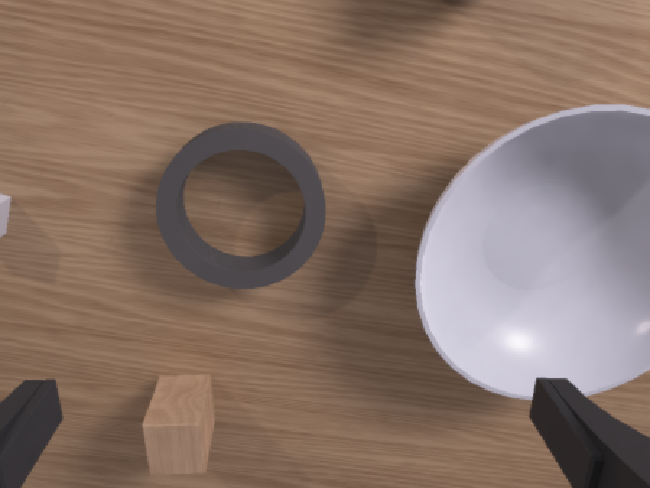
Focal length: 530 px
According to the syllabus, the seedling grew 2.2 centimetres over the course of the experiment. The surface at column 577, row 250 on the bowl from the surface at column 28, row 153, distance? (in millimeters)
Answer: 354mm
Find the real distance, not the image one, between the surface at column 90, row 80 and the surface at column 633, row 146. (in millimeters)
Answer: 317mm
